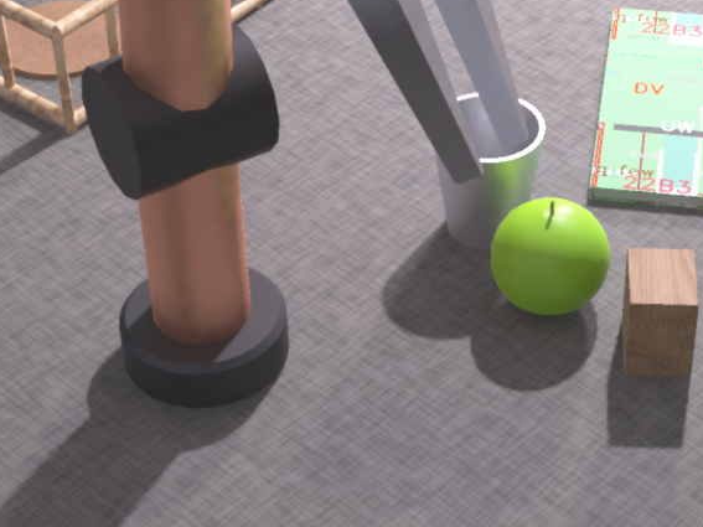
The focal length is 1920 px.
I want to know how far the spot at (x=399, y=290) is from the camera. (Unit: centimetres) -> Estimated at 118 cm.
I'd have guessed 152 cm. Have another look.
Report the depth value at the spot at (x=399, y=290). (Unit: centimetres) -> Somewhere near 118 cm.
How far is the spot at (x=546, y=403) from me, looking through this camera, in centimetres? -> It's roughly 110.3 cm from the lens.
